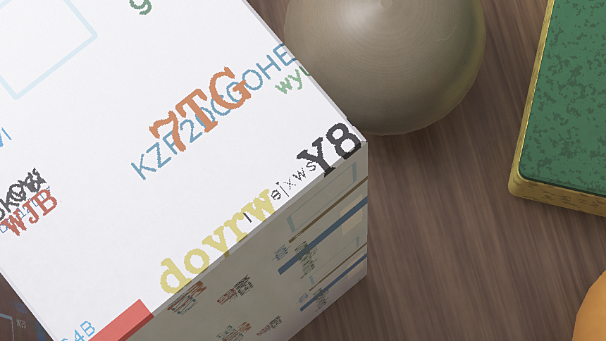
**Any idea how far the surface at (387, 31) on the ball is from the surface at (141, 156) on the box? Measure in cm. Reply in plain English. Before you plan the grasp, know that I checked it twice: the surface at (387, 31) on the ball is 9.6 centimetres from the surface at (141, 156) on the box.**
The vector from the surface at (387, 31) on the ball to the surface at (141, 156) on the box has a length of 9.6 centimetres.

